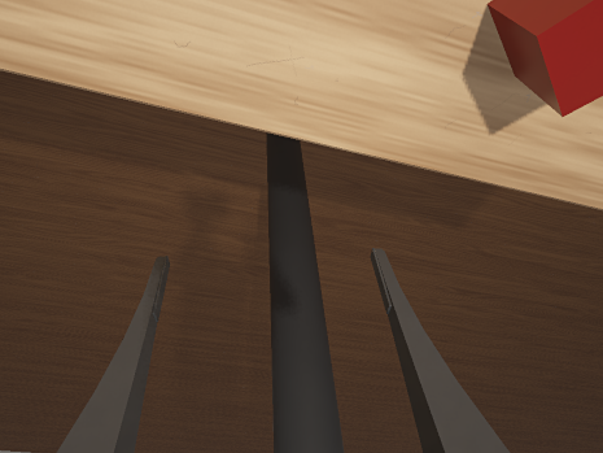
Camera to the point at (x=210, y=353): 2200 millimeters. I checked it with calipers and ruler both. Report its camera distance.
2200 millimeters.
